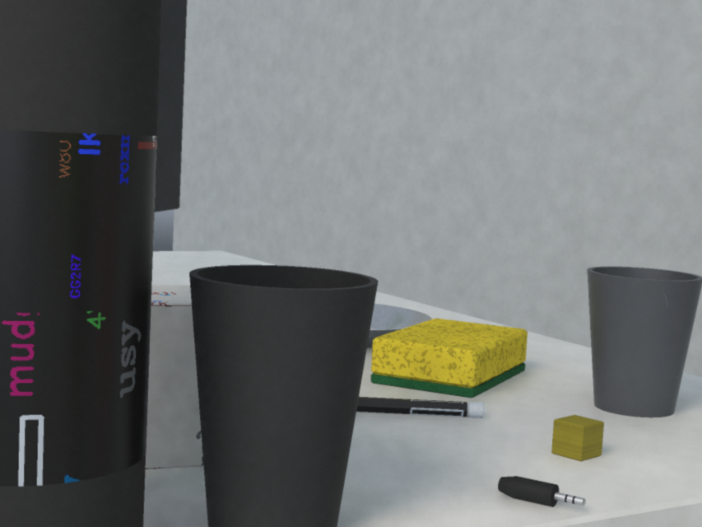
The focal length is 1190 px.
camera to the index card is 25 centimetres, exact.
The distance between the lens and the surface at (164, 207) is 108 centimetres.
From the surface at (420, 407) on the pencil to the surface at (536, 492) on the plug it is 16 centimetres.
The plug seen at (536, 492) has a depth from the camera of 53 centimetres.
